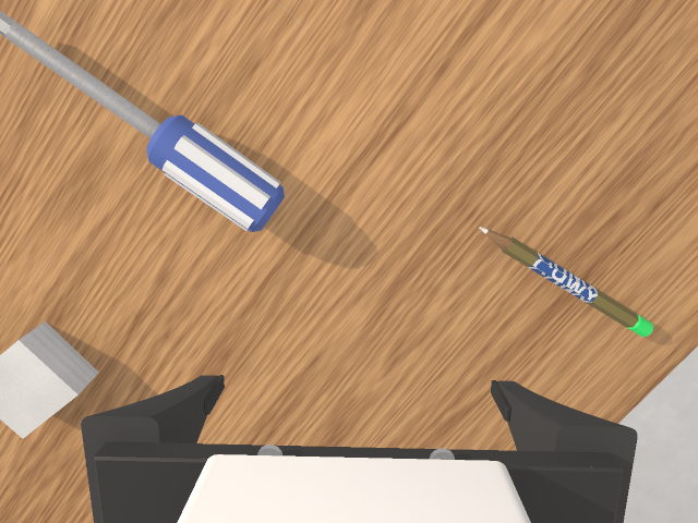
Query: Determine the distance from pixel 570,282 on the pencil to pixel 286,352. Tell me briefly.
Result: Pixel 570,282 on the pencil and pixel 286,352 are 14.1 centimetres apart.
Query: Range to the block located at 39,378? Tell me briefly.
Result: The depth of the block located at 39,378 is 22.4 centimetres.
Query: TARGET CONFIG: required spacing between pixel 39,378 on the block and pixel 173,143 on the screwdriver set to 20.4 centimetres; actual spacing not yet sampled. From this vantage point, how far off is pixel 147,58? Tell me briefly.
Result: The depth at pixel 147,58 is 20.8 centimetres.
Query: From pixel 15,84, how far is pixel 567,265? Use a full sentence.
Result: The vector from pixel 15,84 to pixel 567,265 has a length of 26 centimetres.
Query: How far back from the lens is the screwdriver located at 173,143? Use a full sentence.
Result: Relative to the camera, the screwdriver located at 173,143 sits at a depth of 19.4 centimetres.
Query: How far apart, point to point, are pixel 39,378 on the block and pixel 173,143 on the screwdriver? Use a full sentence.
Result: Pixel 39,378 on the block and pixel 173,143 on the screwdriver are 12.6 centimetres apart.
